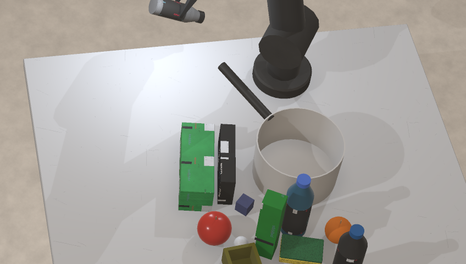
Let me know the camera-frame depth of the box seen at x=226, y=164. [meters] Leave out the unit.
3.07
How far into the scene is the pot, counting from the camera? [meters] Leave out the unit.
3.23
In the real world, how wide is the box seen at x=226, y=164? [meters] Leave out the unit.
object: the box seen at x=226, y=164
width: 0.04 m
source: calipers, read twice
0.04
